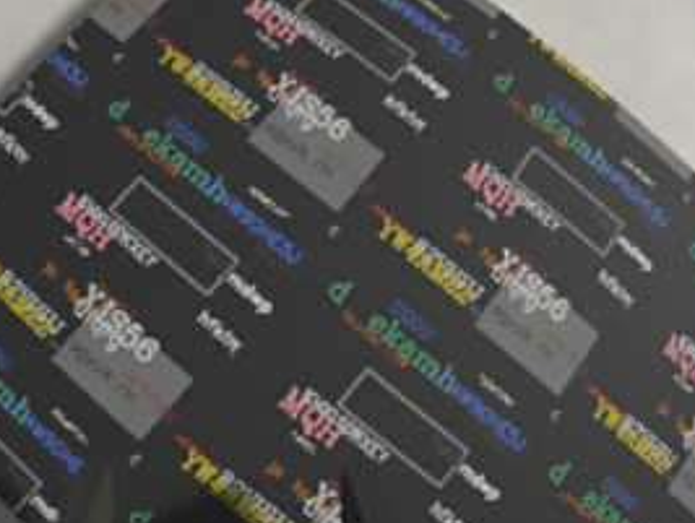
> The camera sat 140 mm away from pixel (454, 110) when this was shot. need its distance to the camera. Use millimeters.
140 millimetres
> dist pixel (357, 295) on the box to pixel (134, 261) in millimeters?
around 43 millimetres
